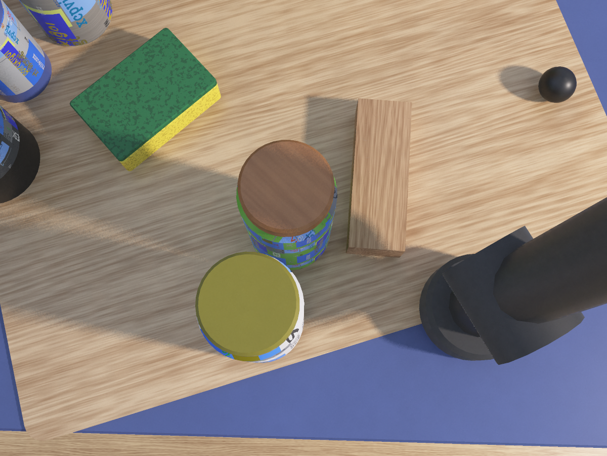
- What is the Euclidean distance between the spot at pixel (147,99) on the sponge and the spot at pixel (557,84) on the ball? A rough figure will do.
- ~34 centimetres.
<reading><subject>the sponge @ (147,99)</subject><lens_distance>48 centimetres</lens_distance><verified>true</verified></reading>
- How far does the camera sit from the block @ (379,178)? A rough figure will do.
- ~47 centimetres.
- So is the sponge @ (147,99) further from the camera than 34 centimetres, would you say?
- Yep.
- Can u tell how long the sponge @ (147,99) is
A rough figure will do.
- ~10 centimetres.
